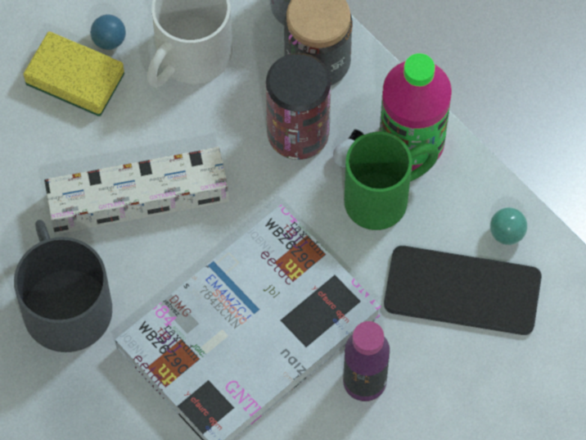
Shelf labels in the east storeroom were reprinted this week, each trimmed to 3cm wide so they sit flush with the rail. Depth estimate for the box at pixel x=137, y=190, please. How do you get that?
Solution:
Real span ≈ 18.1 cm
Edges: (49, 206), (224, 174)
Apparent span = sqrt((224 - 49)^2 + (206 - 174)^2) = 178 px
Focal length ≈ 2360 px
Distance = focal length * real span / apparent span = 2360 * 18.1 / 178 = 240.0 cm
